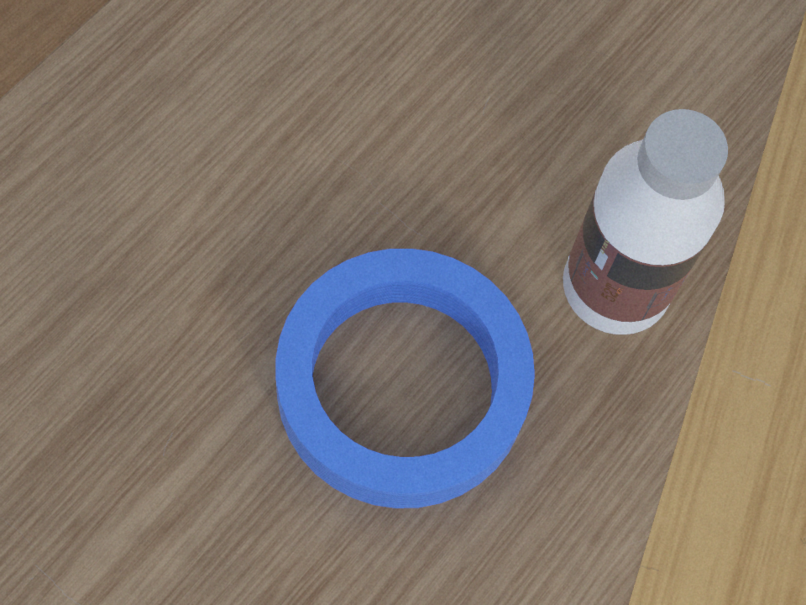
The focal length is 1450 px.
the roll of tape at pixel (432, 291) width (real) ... 10 cm
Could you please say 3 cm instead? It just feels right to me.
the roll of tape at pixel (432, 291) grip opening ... 10 cm
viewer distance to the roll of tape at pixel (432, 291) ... 61 cm
